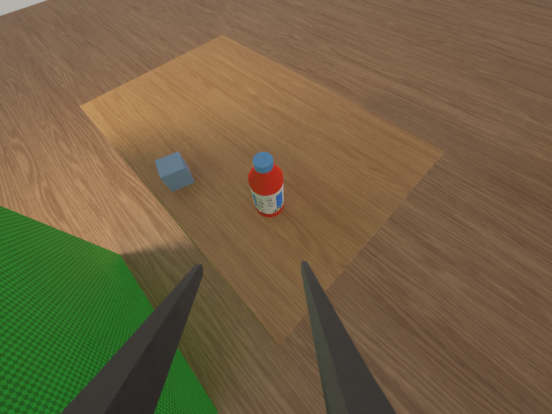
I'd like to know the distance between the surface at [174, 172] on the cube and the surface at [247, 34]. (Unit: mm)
2297 mm.
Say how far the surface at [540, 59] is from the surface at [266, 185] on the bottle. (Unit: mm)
2708 mm.
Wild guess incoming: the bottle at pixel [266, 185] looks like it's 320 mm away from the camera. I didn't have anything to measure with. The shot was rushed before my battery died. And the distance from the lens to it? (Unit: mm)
331 mm.
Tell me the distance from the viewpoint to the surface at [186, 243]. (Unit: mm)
1096 mm.
